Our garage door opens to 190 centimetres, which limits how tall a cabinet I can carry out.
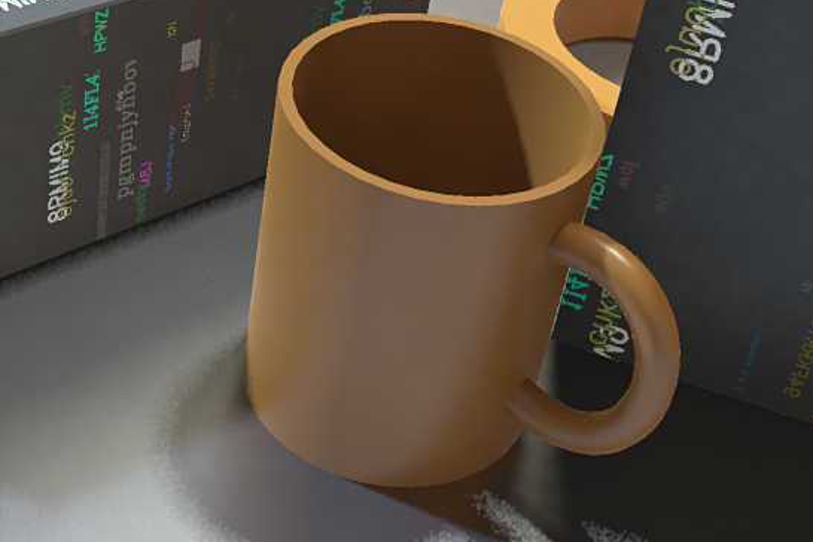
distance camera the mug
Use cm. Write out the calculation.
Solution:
Actual size ~ 9.3 cm
Edge pixels: (259, 231), (655, 281)
Apparent size = sqrt((655 - 259)**2 + (281 - 231)**2) = 399 px
Focal length ~ 1600 px
Depth = focal length * actual size / apparent size = 1600 * 9.3 / 399 = 37.3 cm
